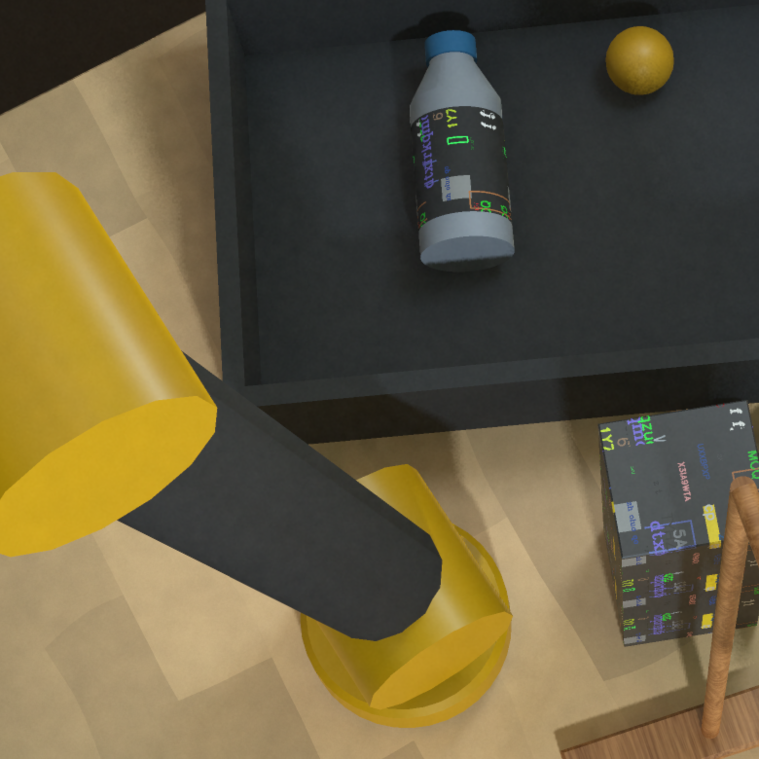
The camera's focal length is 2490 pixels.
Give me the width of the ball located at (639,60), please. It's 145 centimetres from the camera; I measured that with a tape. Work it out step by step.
Depth = 145.0 cm, as given
Edge pixels: (615, 84), (664, 36)
Apparent span = √((664 − 615)² + (84 − 36)²) = 69 px
Real span = depth × apparent span ÷ focal length = 145.0 × 69 ÷ 2490 = 4.0 cm
